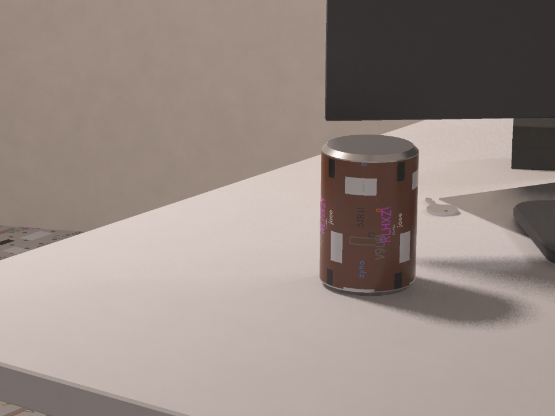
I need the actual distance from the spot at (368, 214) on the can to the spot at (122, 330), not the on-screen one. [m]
Approximately 0.21 meters
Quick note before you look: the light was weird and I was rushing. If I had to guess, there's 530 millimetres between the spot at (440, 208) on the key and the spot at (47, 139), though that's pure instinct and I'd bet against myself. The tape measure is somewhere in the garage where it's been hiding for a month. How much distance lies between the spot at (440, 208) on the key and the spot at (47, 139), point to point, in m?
Approximately 3.04 meters
